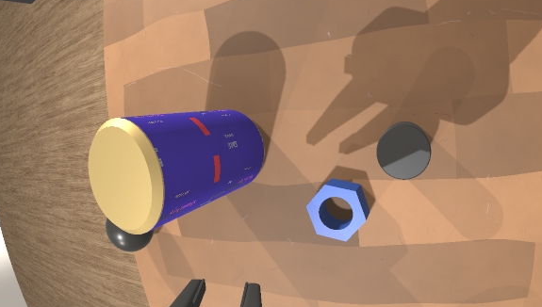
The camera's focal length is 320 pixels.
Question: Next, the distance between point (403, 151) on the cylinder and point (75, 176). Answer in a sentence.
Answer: From point (403, 151) on the cylinder to point (75, 176) it is 217.9 centimetres.

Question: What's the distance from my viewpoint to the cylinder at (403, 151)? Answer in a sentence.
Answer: Seen from the camera, the cylinder at (403, 151) lies at a depth of 17.7 centimetres.

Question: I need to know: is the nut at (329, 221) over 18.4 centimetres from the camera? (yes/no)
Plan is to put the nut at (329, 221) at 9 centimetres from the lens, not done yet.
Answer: yes

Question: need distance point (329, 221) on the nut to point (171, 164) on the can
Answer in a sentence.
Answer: Measured point to point, point (329, 221) on the nut and point (171, 164) on the can are 12.8 centimetres apart.

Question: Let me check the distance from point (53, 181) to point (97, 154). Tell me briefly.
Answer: Point (53, 181) and point (97, 154) are 243.5 centimetres apart.

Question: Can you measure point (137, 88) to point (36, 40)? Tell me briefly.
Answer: As the crow flies, point (137, 88) to point (36, 40) is 252.1 centimetres.

